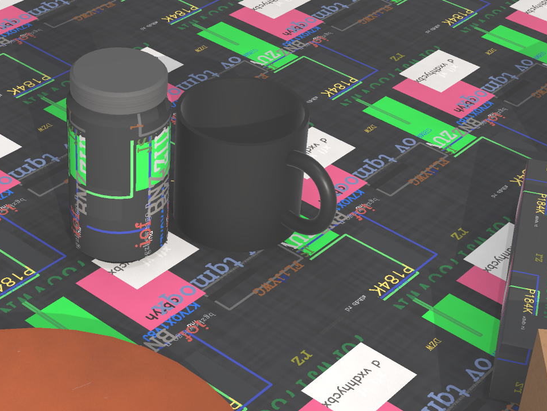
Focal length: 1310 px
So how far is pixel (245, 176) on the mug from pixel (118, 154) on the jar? 8.1 cm
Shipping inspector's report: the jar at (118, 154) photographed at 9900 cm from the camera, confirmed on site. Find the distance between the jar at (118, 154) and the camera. About 74.3 cm, going by the photo. Is 9900 cm a typo?
